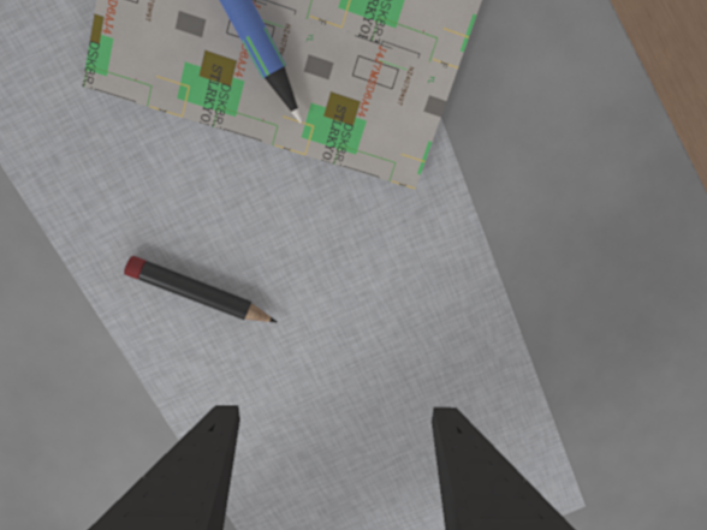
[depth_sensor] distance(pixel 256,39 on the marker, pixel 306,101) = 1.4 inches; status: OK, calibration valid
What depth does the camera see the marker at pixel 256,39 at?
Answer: 9.4 inches from the camera.
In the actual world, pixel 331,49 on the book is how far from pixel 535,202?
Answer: Straight line: 5.2 inches.
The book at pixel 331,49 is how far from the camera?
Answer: It's 10 inches away.
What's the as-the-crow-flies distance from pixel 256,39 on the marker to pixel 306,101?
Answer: It's 1.4 inches, as stated.
